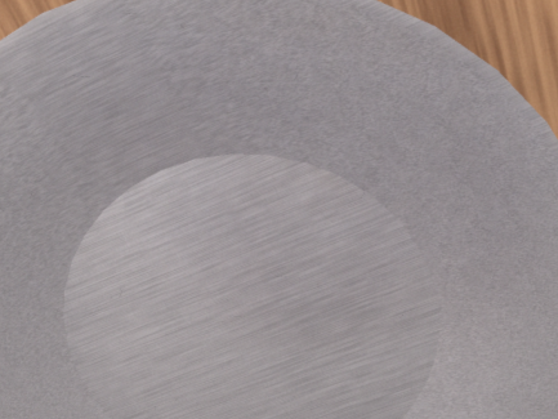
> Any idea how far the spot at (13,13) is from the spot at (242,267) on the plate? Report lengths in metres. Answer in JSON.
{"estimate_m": 0.108}
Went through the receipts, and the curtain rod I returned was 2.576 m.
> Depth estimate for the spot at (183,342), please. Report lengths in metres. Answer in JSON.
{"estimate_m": 0.201}
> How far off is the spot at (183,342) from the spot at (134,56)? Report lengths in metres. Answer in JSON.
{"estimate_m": 0.106}
